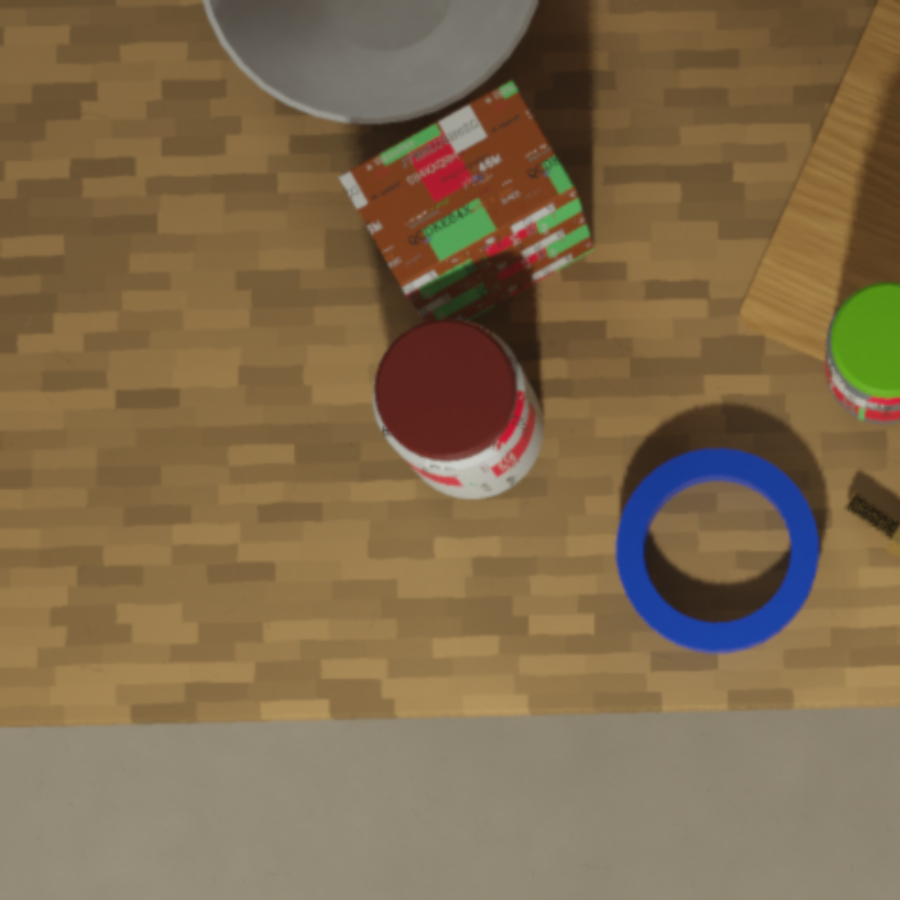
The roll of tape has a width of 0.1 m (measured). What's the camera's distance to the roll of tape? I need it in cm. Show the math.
True span ≈ 10.0 cm (as stated)
Endpoints: (645, 479), (789, 622)
Span in the image = √((789 - 645)² + (622 - 479)²) = 203 px
Focal length ≈ 3410 px
Depth = focal length × true span / span in the image = 3410 × 10.0 / 203 = 168.0 cm
